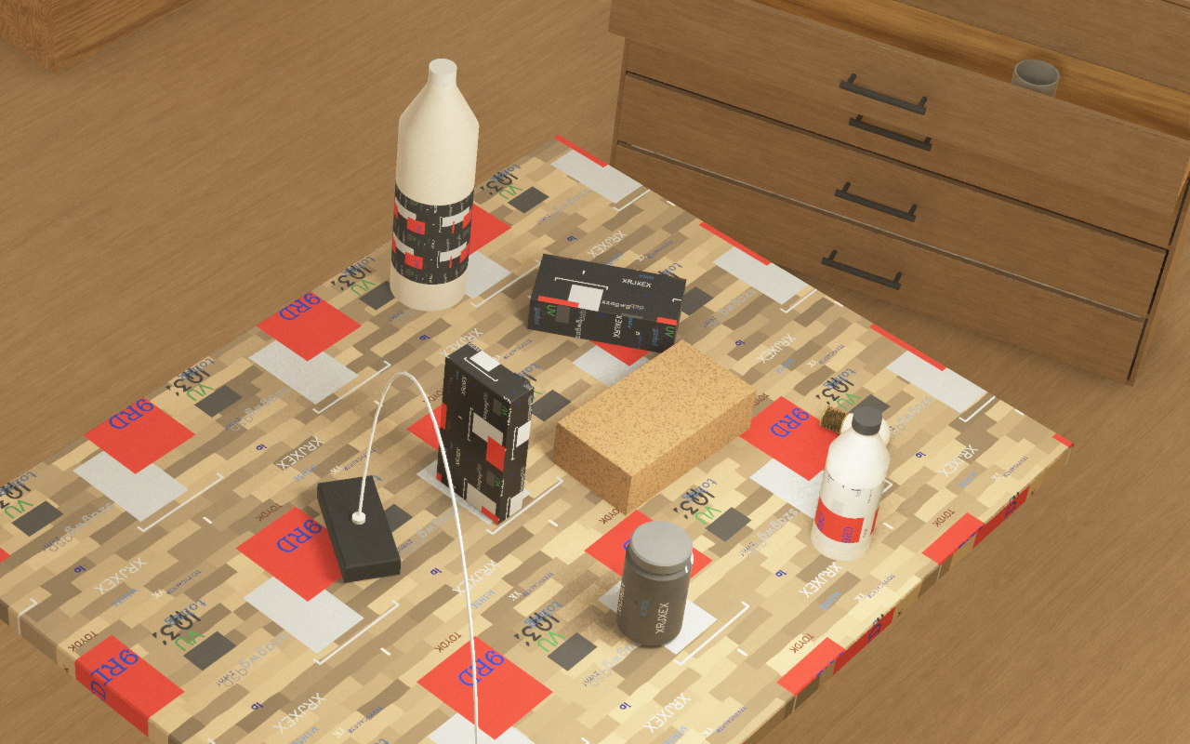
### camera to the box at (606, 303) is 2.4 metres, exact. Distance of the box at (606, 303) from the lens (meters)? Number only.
2.4

